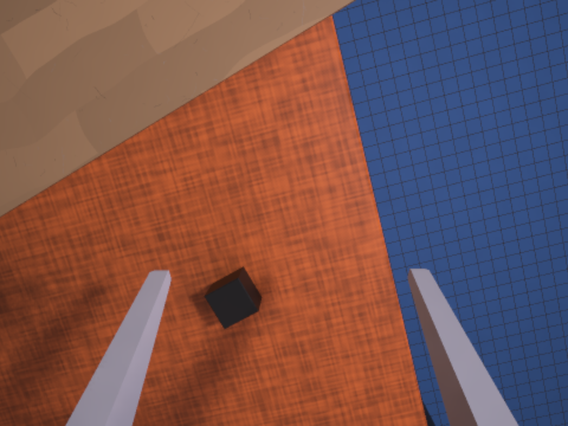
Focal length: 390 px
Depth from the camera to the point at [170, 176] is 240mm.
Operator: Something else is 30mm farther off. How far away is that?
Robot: 270mm
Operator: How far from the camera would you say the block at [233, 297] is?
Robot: roughly 226mm
